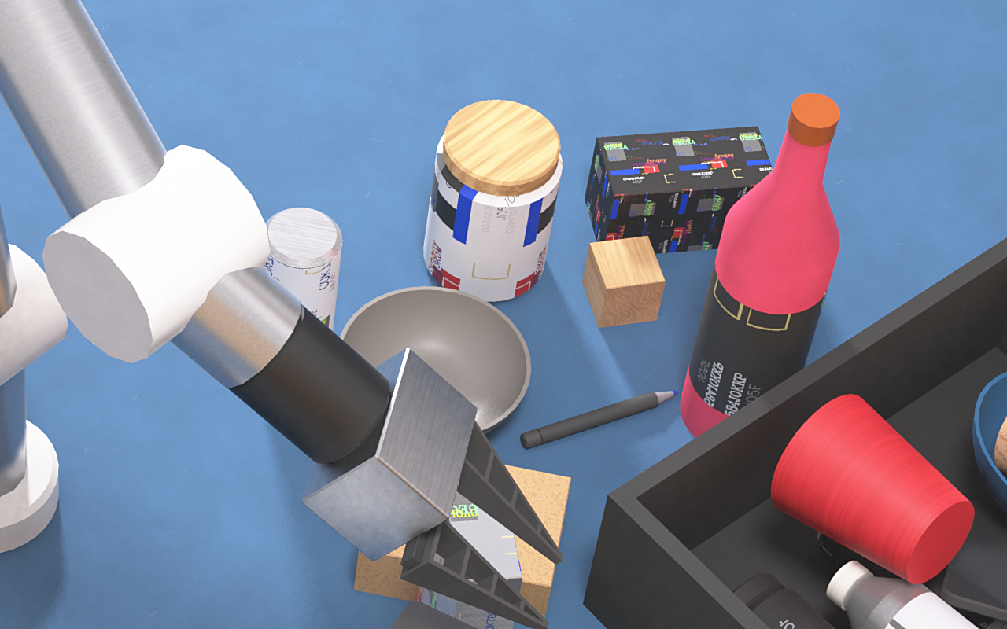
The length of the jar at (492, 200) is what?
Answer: around 0.14 m
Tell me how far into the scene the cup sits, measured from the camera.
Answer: Approximately 1.88 m.
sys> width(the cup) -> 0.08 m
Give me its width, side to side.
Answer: 0.08 m, going by the figure you gave.
